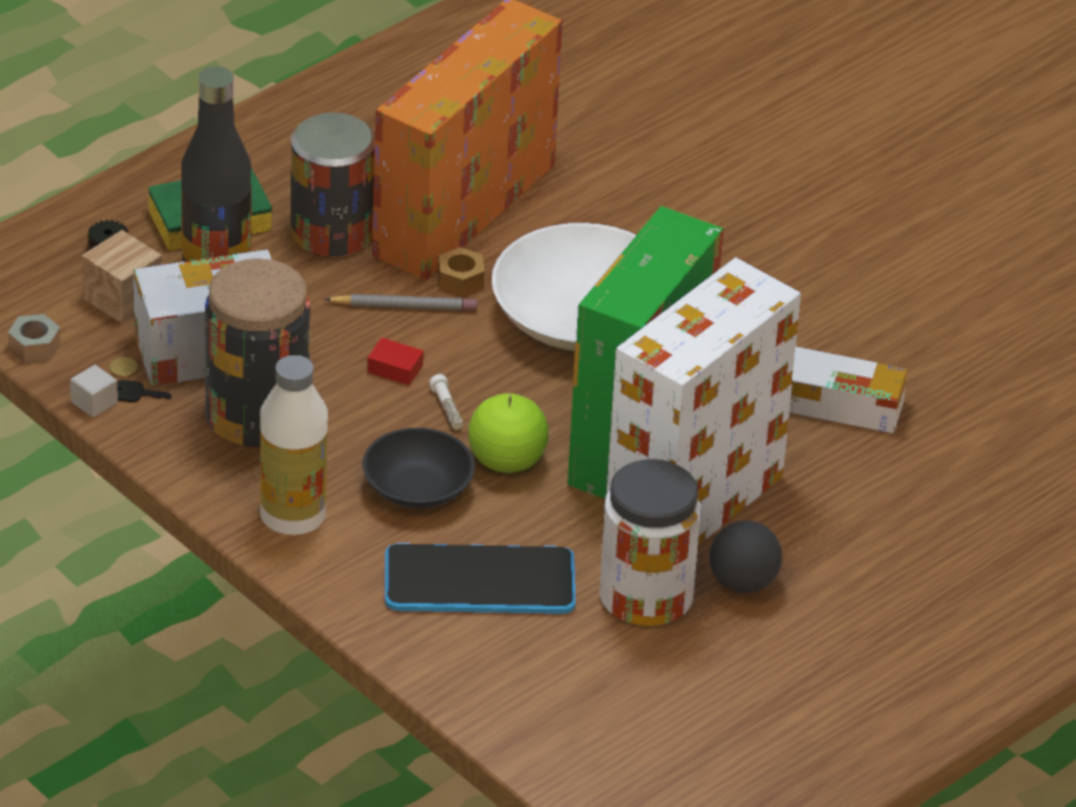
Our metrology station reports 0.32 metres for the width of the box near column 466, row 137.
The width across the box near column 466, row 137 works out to 0.32 metres.
